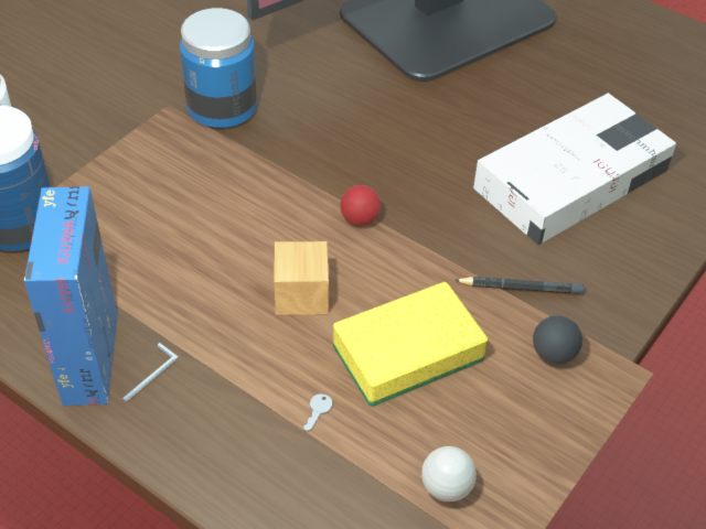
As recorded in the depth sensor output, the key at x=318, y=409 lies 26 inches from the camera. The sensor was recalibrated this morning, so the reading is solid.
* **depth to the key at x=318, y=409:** 26 inches
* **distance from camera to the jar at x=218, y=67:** 30.9 inches
